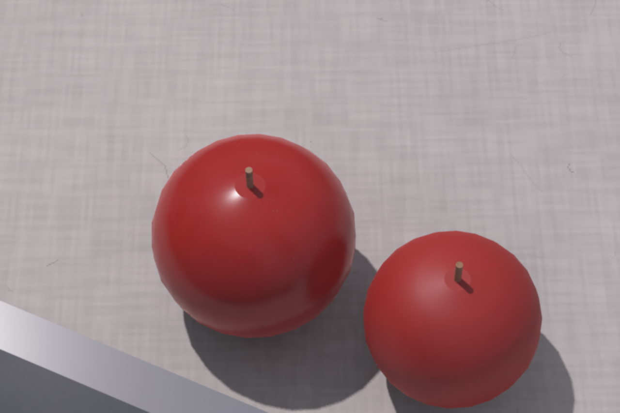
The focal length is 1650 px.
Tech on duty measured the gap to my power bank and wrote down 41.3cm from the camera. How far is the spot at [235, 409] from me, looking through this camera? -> approx. 37.3cm
